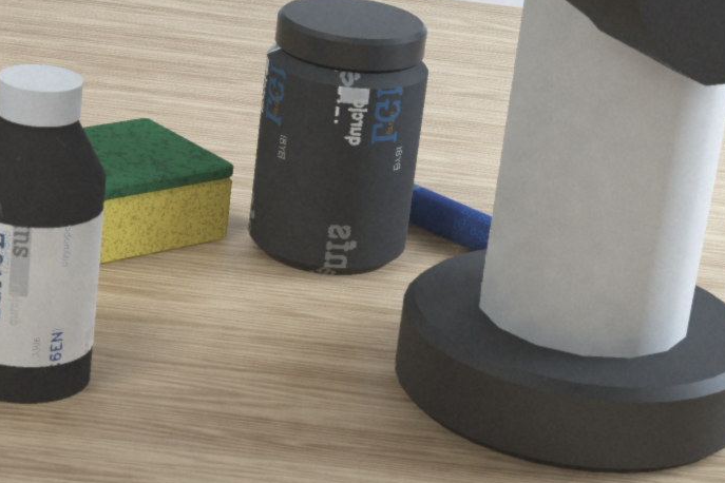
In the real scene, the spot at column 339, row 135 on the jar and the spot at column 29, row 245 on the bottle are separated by 0.183 m, point to point.
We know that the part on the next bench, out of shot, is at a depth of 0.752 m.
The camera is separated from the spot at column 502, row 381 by 0.825 m.
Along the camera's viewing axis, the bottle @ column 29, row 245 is 0.808 m out.
